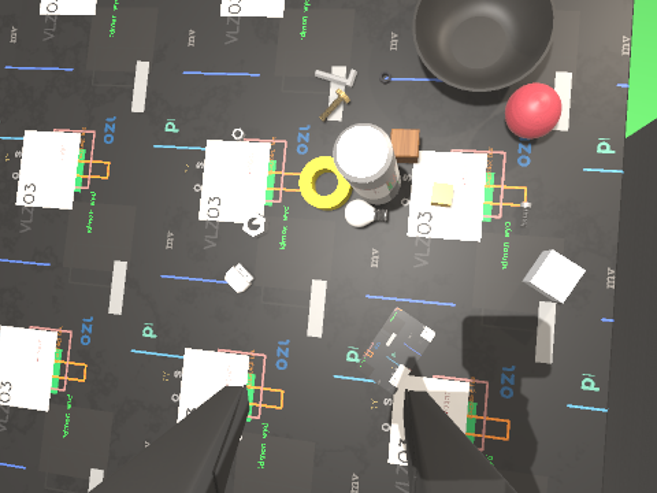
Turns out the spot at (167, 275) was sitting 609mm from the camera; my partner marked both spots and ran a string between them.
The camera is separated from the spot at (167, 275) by 609mm.
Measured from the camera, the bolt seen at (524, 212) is 499mm away.
